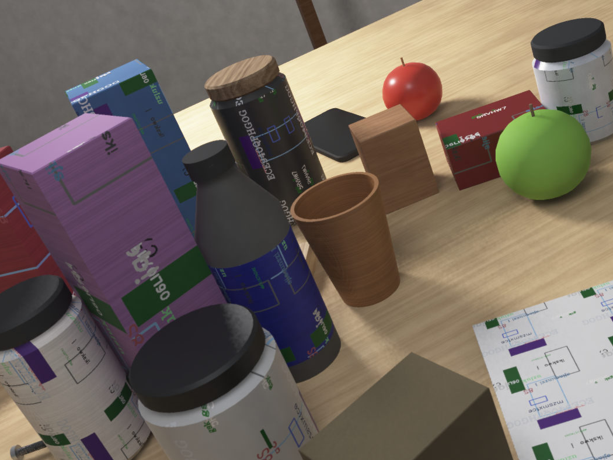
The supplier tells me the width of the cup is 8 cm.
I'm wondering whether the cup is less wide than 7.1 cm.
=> no
